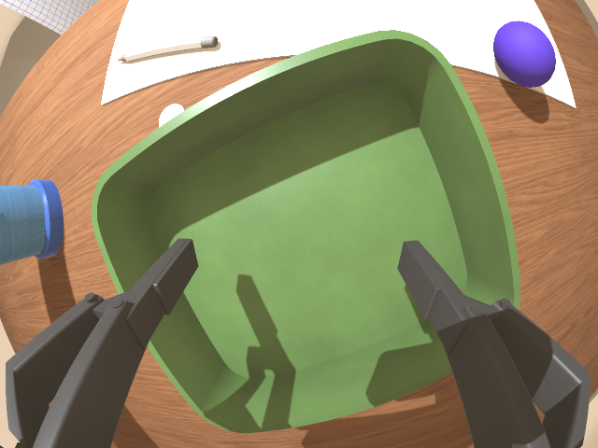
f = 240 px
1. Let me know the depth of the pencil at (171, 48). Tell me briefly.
Somewhere near 13.7 cm.
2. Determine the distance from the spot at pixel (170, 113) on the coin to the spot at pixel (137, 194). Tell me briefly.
roughly 6.5 cm
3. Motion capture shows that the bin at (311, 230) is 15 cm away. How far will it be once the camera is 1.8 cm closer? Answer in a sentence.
It works out to 13.2 cm.
